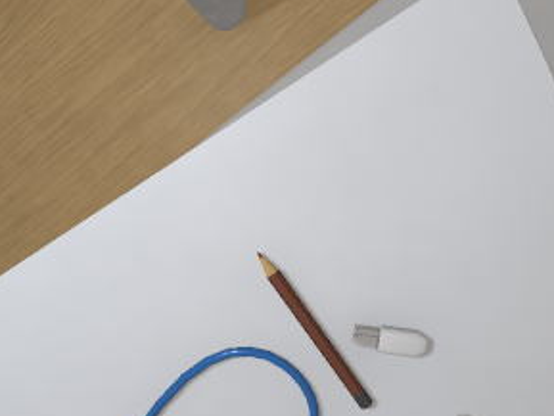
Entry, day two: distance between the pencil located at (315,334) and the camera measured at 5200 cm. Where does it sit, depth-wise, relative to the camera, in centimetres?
About 28.3 cm, going by the photo. Is 5200 cm a typo?

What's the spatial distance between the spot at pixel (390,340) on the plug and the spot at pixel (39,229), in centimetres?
106.2 cm

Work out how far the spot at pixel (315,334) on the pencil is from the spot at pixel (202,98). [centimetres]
85.9 cm

